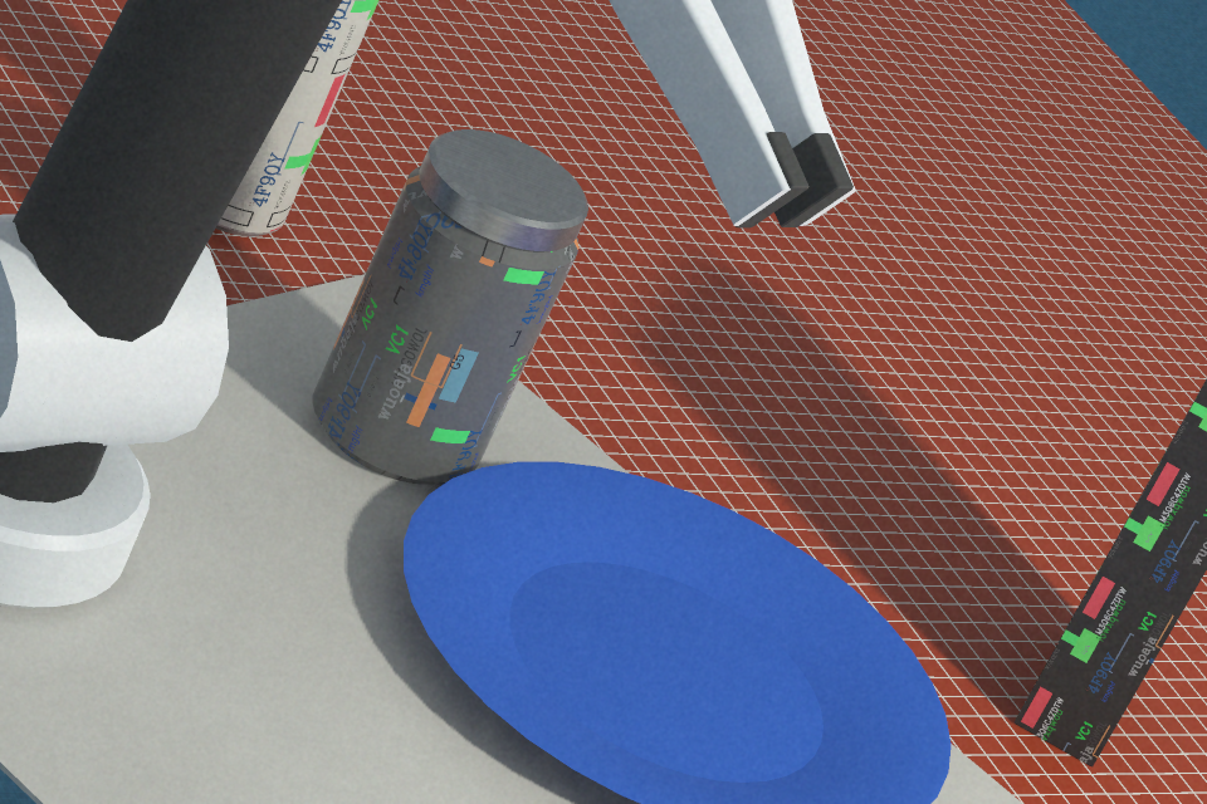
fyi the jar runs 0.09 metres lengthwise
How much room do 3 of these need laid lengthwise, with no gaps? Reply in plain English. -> It works out to 0.27 metres.
